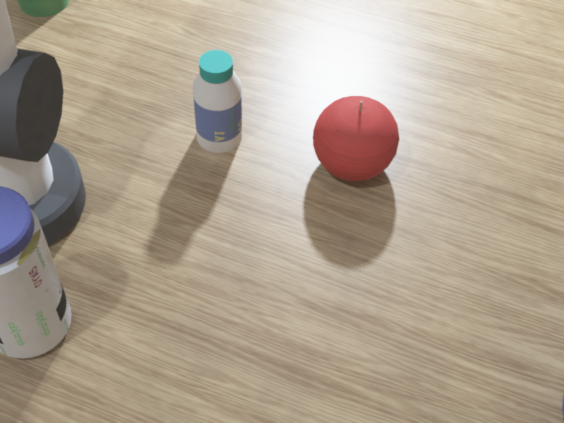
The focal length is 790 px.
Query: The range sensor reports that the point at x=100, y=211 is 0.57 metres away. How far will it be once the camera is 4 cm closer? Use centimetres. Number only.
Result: 53
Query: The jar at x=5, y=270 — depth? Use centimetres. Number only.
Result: 41.9
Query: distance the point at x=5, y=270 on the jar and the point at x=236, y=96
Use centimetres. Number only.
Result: 22.2
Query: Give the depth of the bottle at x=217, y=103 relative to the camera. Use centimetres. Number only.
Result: 56.5
